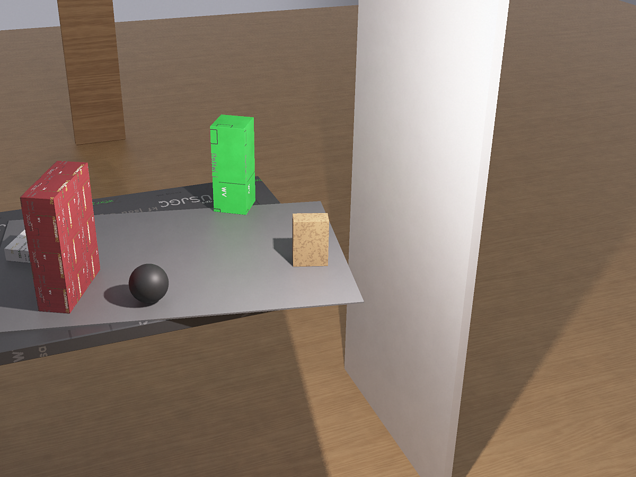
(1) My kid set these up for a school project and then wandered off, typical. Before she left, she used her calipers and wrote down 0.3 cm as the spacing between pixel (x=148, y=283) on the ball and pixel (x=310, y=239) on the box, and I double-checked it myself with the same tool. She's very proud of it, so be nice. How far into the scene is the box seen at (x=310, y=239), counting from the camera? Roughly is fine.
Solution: ~1.5 m
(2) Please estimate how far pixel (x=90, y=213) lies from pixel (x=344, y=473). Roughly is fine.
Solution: ~0.9 m
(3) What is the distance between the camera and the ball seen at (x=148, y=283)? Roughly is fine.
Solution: ~1.4 m
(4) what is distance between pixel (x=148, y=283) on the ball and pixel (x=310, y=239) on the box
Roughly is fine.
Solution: That 0.3 cm doesn't fit this picture. I'd estimate 0.3 m.
